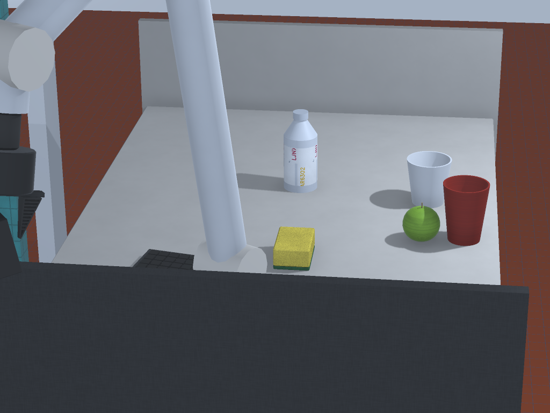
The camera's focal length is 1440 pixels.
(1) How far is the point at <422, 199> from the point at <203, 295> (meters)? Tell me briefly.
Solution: About 0.93 m.
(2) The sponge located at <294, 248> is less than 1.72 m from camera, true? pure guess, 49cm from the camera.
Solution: no
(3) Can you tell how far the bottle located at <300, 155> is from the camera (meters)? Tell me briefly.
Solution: Around 2.79 m.
